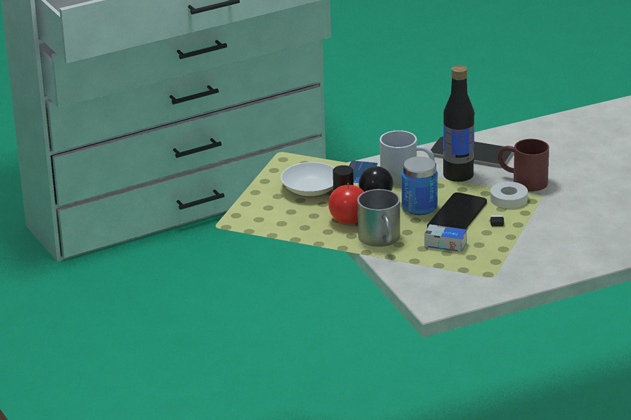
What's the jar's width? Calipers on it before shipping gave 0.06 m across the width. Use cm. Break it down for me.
True span ≈ 6.0 cm, as given
There's nothing to calculate: the width is 6.0 cm.
